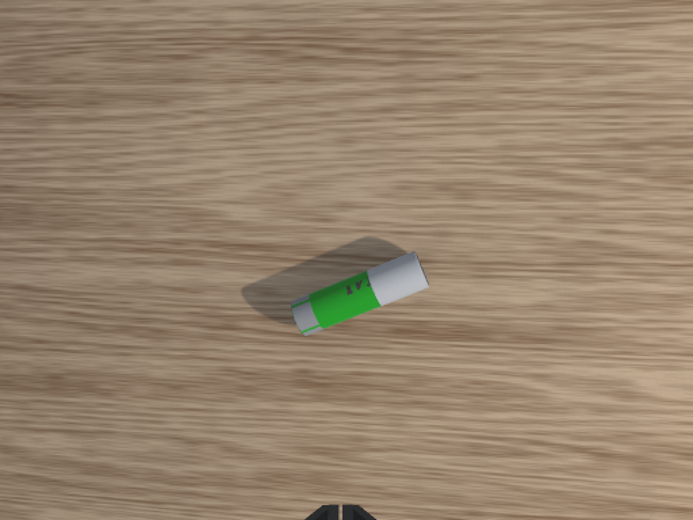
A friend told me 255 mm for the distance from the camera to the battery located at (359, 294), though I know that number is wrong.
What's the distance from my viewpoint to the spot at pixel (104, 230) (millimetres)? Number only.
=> 248
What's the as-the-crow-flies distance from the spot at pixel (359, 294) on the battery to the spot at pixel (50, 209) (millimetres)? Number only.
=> 134
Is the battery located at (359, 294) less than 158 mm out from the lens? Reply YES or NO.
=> NO.
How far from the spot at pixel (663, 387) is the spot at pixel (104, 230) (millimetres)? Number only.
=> 222
